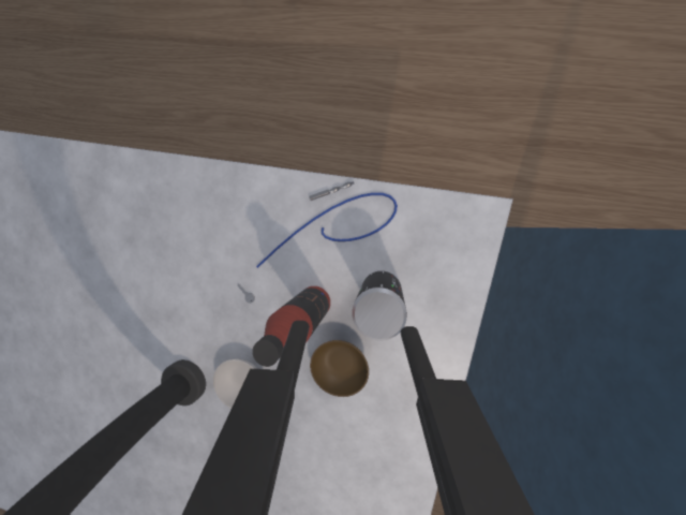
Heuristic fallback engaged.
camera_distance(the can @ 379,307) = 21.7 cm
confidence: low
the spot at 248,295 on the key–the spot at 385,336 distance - 27.8 cm.
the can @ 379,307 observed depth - 29.2 cm.
